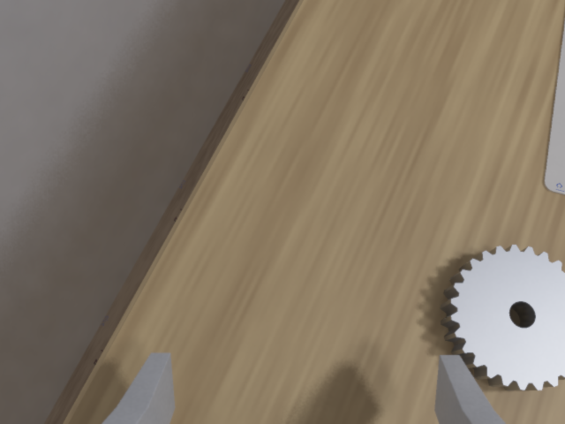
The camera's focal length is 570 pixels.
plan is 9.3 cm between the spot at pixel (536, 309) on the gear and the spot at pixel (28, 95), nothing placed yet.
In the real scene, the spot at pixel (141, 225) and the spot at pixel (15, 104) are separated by 38.2 cm, point to point.
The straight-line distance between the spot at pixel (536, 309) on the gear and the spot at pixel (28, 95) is 40.1 cm.
